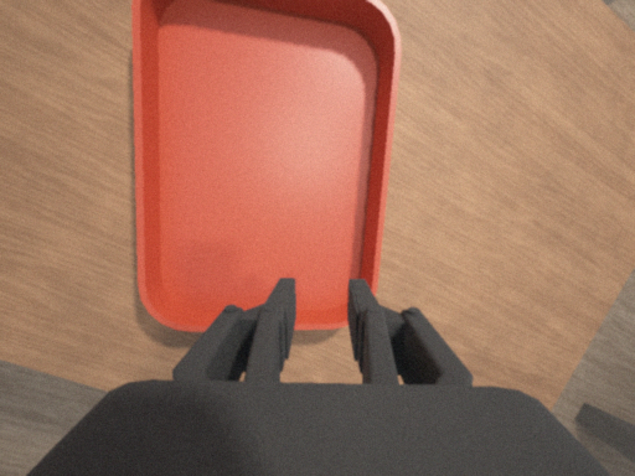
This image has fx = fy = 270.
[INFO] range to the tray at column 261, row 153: 10.3 inches.
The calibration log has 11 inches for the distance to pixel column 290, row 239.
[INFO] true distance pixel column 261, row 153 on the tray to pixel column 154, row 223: 4.6 inches.
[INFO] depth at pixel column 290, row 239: 11 inches.
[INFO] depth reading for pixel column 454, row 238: 12.4 inches.
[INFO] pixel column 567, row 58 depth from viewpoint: 12.1 inches.
